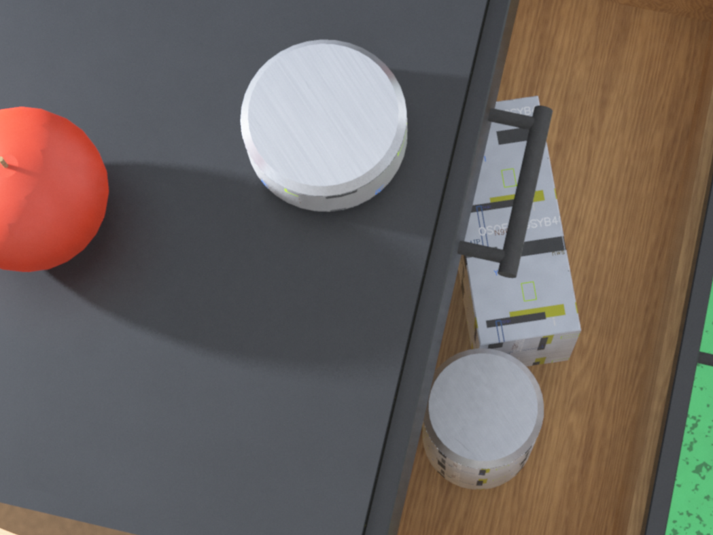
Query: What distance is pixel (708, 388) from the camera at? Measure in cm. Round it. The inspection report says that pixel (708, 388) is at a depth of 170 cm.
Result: 170 cm
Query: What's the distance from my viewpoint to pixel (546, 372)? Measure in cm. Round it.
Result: 96 cm
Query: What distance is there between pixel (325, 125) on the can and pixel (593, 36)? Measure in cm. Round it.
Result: 35 cm
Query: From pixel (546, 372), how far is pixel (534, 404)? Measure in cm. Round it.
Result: 11 cm
